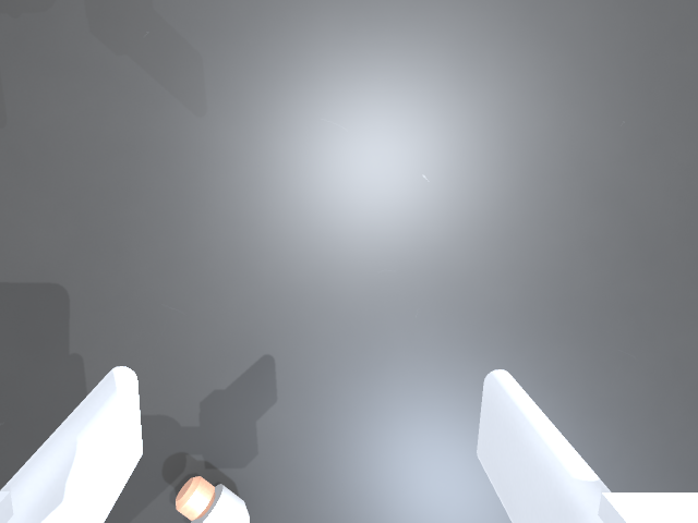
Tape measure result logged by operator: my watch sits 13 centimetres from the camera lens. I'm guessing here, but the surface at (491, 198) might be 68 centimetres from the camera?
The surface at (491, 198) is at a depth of 26.6 centimetres.
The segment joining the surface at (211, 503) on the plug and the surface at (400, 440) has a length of 10.2 centimetres.
